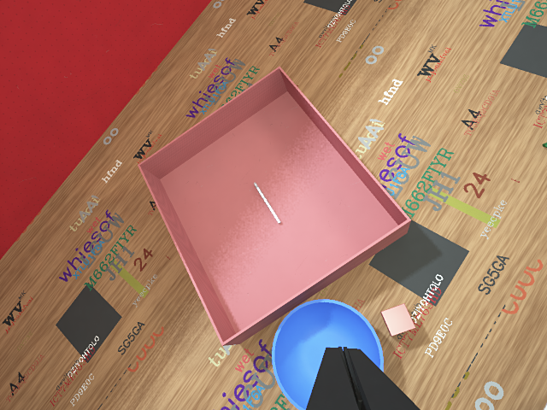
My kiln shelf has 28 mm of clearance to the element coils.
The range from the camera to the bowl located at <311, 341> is 371 mm.
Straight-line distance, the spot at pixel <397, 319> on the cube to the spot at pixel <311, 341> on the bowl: 93 mm.
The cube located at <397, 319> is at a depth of 338 mm.
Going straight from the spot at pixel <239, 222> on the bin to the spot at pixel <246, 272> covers 65 mm.
